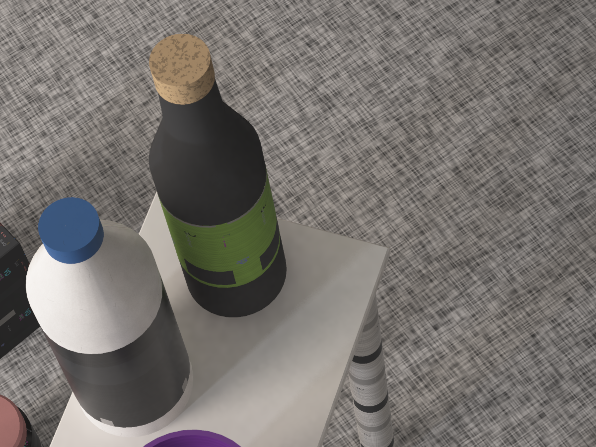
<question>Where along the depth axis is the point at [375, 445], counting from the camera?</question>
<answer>132.4 cm.</answer>
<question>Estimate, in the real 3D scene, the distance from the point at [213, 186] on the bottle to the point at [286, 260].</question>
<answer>15.4 cm.</answer>
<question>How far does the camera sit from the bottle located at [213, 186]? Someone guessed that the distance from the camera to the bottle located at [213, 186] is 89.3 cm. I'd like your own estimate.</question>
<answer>98.2 cm.</answer>
